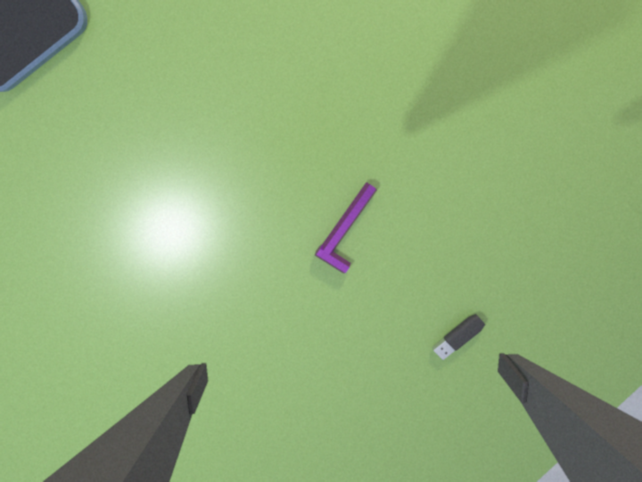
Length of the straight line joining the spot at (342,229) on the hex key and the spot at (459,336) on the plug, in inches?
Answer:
From the spot at (342,229) on the hex key to the spot at (459,336) on the plug it is 4.8 in.
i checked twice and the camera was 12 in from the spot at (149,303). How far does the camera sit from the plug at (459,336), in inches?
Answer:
The range from the camera to the plug at (459,336) is 12.5 in.
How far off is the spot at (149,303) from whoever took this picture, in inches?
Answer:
The camera is separated from the spot at (149,303) by 12 in.
